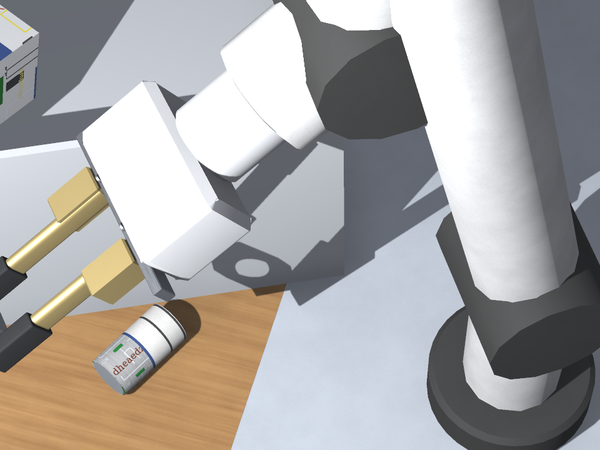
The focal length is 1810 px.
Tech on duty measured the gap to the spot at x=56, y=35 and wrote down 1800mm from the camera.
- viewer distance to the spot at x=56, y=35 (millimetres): 1800
